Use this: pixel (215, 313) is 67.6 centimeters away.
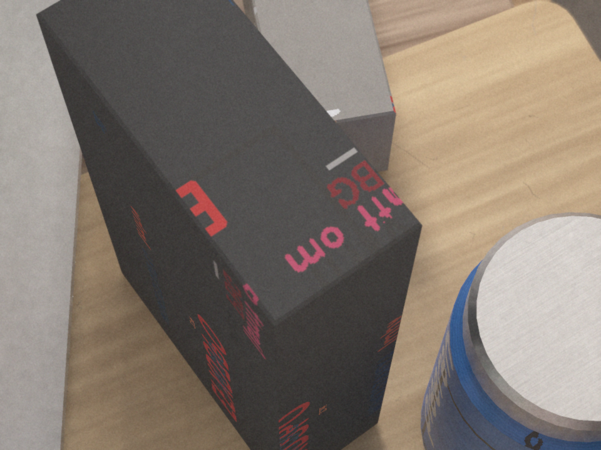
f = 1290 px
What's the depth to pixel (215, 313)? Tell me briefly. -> From what you told me, 67.6 centimeters.
